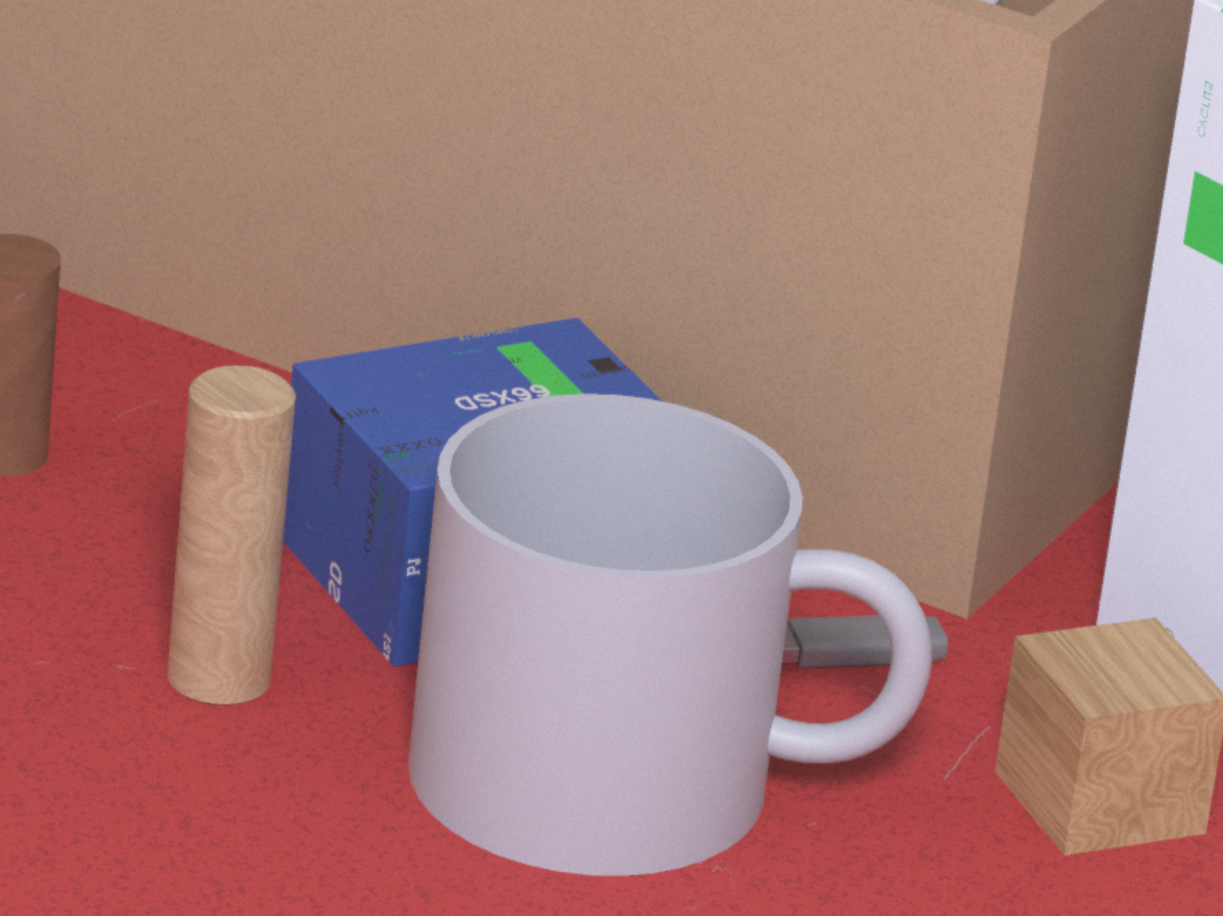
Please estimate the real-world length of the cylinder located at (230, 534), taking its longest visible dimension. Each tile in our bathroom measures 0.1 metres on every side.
Around 0.09 metres
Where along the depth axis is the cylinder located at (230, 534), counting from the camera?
Around 1.57 metres
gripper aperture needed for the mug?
Around 0.12 metres
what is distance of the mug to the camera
Around 1.52 metres
